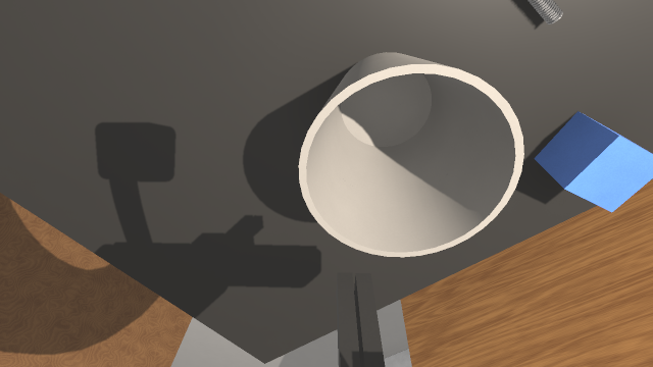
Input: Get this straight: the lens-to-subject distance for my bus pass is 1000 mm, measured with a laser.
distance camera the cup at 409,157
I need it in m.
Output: 0.202 m.
